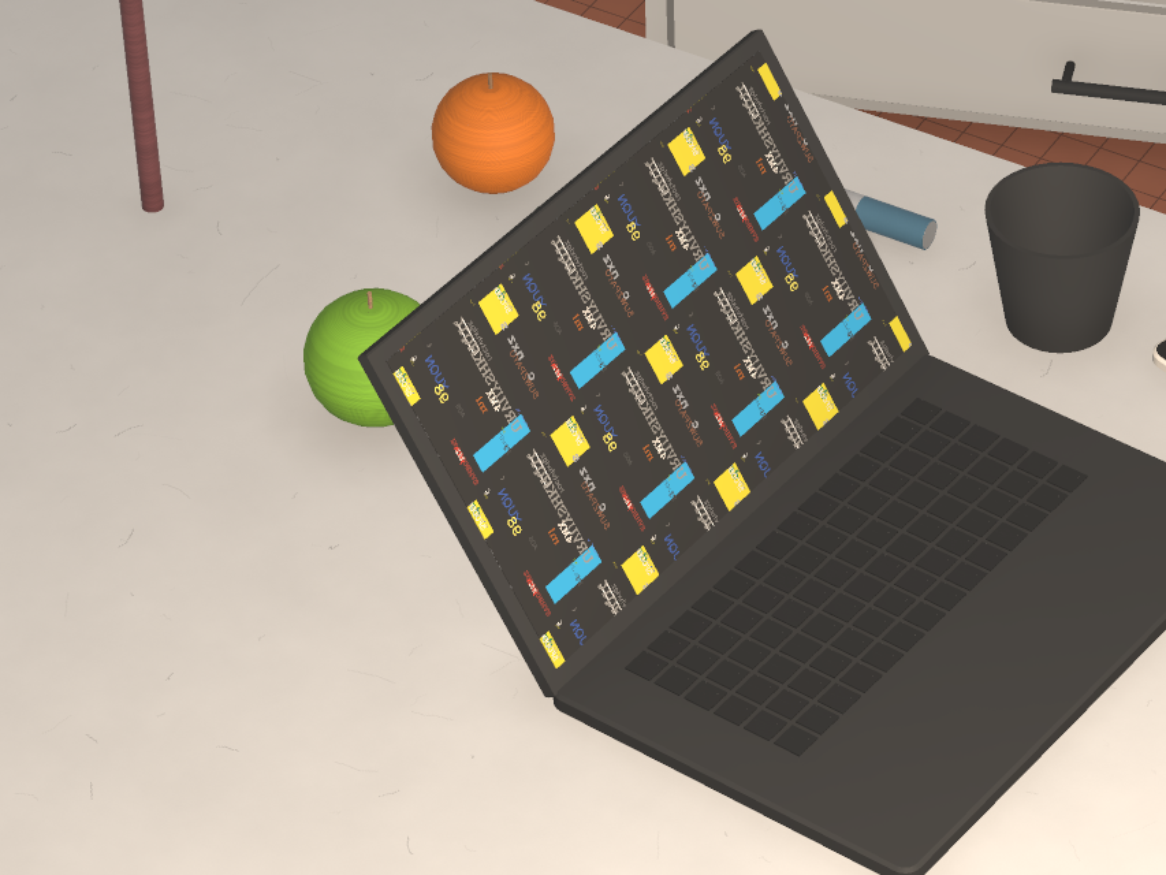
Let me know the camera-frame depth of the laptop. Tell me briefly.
About 2.9m.
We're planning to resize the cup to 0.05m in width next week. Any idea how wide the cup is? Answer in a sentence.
It measures about 0.07m.
